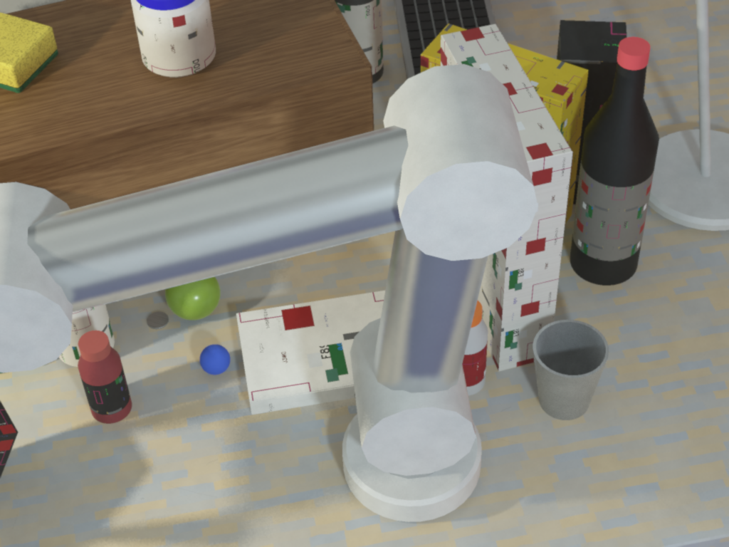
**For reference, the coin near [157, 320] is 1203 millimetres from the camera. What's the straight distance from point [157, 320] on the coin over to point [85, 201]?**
131 millimetres

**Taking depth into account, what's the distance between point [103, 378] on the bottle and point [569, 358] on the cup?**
383 millimetres

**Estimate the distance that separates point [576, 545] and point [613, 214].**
I get 288 millimetres.

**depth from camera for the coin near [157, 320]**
1203 millimetres, as you mentioned.

